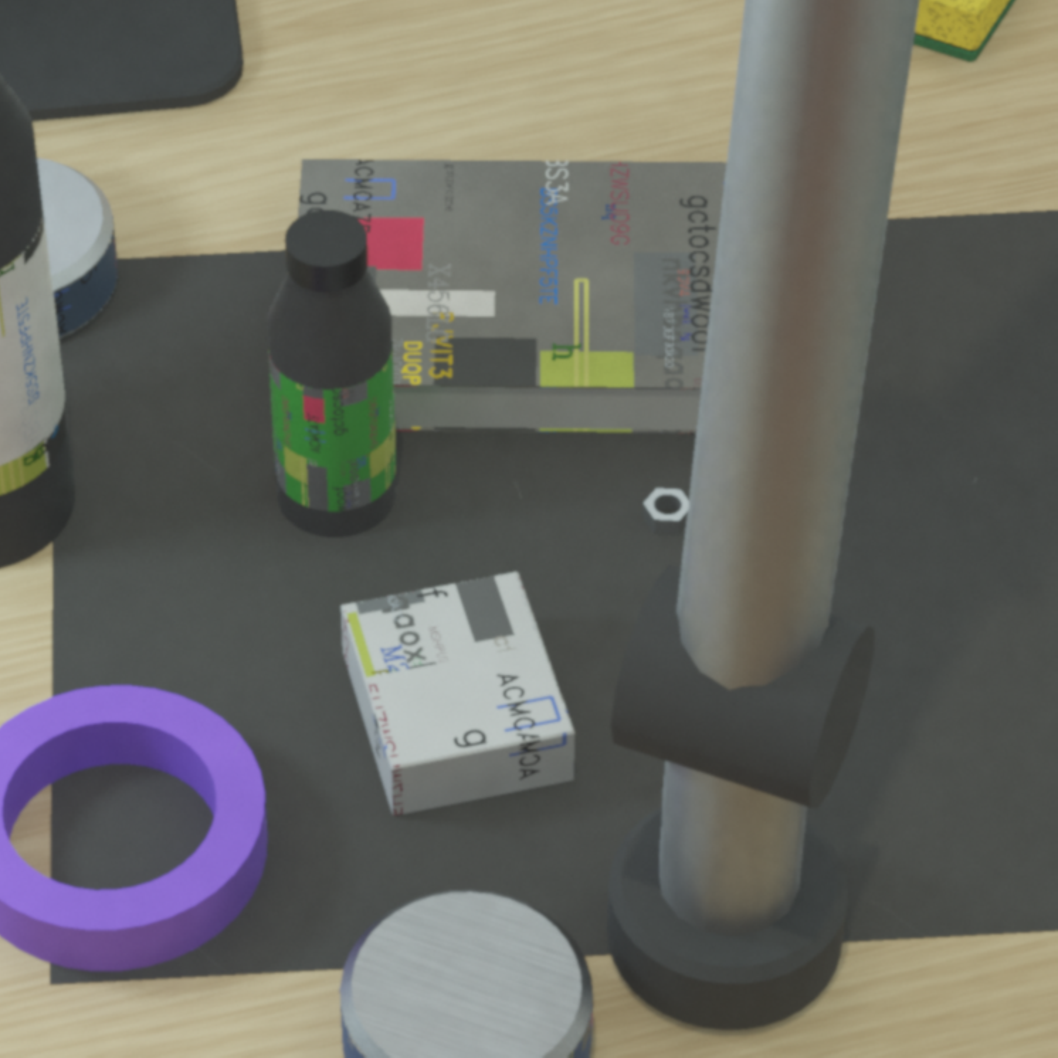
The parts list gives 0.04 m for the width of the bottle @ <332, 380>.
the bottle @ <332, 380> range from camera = 1.24 m
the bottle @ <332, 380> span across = 0.04 m
